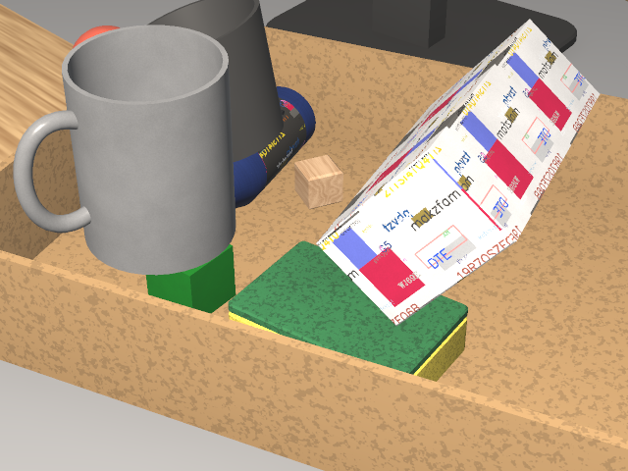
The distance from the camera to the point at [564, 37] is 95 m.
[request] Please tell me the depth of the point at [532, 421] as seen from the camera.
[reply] 50.6 cm
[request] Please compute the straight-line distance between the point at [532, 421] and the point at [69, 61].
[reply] 30.5 cm
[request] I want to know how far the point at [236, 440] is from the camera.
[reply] 60 cm
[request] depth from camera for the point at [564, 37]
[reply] 95 m can't be right. It looks like about 95.3 cm.
